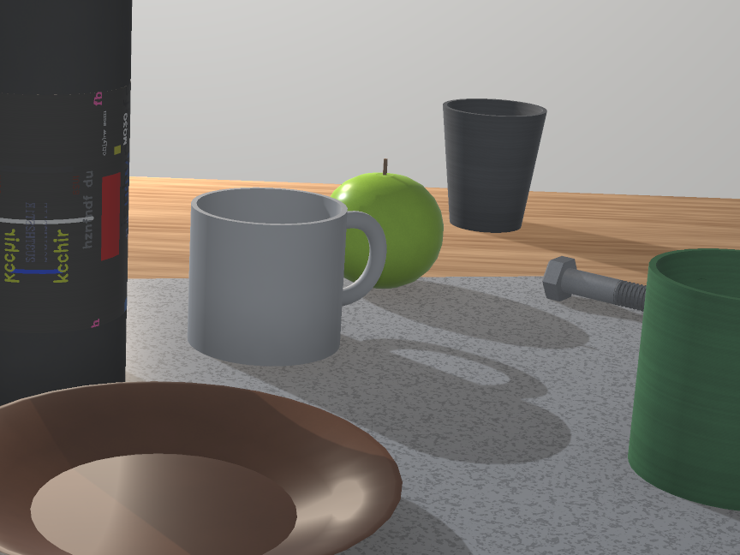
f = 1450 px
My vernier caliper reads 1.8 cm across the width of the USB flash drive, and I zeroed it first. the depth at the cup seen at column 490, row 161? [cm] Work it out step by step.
Real size: about 6.3 cm
Endpoints: (446, 165), (534, 165)
Size in pixels = 534 - 446 = 88 px
Depth = focal length * real size / size in pixels = 1450 * 6.3 / 88 = 103.8 cm
